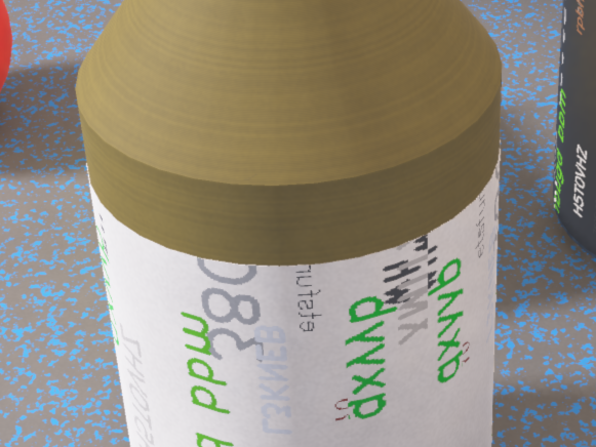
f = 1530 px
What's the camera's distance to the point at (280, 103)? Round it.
22cm

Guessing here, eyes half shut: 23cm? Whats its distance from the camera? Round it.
22cm

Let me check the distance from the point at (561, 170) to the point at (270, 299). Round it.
15cm

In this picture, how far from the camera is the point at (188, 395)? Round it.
25cm

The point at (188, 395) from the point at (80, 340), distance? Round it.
11cm

